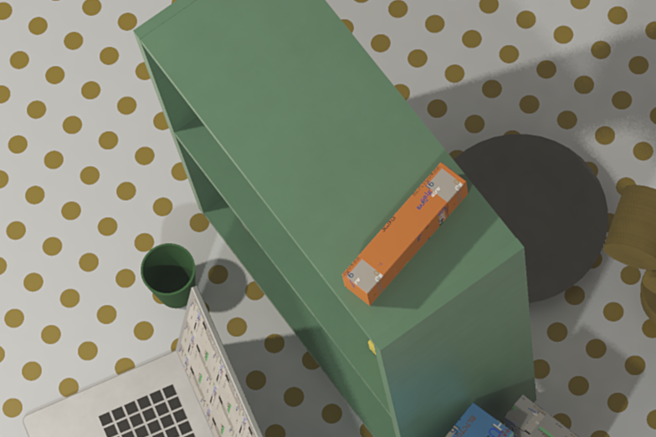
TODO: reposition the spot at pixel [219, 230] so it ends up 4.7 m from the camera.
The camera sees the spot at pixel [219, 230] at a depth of 4.3 m.
